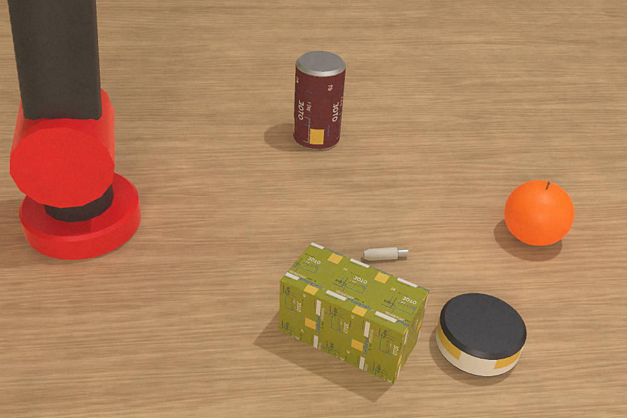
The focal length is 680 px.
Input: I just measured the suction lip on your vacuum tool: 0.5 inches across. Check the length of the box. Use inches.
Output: 5.7
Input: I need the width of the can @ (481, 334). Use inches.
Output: 3.2
